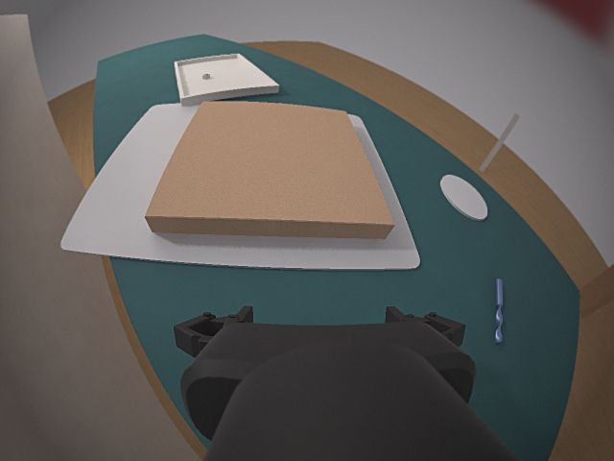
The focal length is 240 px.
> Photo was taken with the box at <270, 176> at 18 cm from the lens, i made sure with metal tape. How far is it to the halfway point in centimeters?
9 cm
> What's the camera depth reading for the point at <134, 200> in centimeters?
About 16.7 cm
